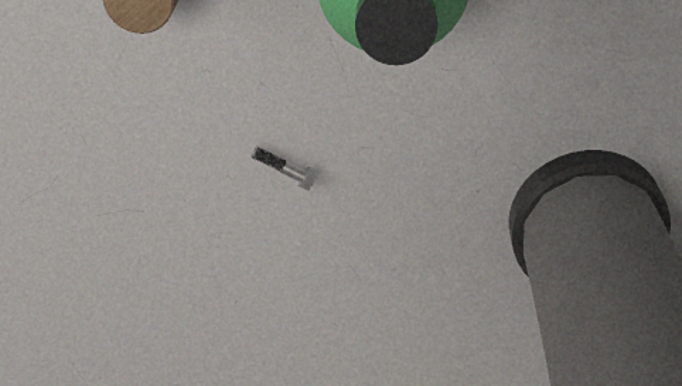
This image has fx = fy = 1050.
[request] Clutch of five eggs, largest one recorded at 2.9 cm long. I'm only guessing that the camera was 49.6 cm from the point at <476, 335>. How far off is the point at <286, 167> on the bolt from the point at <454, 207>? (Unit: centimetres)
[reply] 10.1 cm
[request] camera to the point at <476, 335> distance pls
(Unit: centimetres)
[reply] 65.1 cm, roughly.
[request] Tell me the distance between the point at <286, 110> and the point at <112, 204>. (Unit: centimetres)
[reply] Just about 12 cm.
